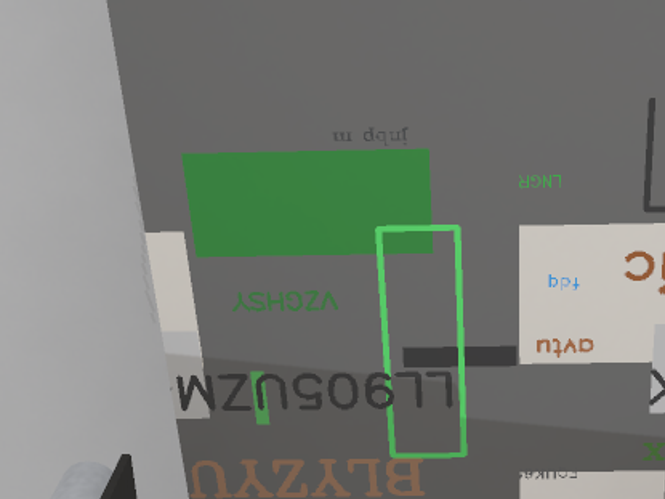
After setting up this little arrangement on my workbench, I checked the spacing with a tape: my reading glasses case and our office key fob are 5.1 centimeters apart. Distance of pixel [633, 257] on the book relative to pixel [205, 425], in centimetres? Around 4 centimeters.
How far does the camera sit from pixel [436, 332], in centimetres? Maybe 10 centimeters.
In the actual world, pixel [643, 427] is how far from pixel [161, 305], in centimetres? Looks like 5 centimeters.
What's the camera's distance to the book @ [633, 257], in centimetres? The camera is 9 centimeters from the book @ [633, 257].
